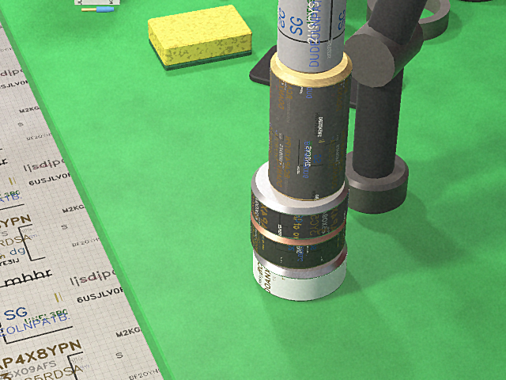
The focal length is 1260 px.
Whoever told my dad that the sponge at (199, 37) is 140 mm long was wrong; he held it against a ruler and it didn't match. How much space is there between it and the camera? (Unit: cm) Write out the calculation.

Physical span ≈ 11.4 cm
Endpoints: (151, 46), (249, 28)
Apparent span = √((249 - 151)² + (46 - 28)²) = 100 px
Distance from the camera = focal length · physical span / apparent span = 1260 · 11.4 / 100 = 143.6 cm
